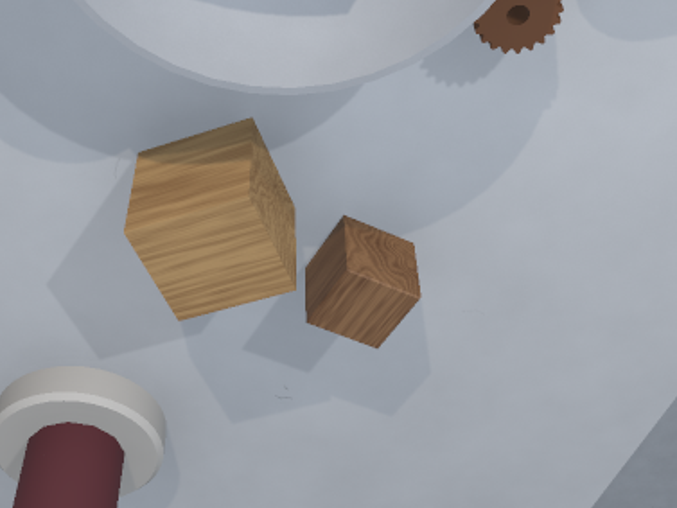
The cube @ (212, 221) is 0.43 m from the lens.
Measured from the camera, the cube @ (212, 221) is 0.43 m away.
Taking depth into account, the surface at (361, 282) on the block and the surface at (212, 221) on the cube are 0.083 m apart.
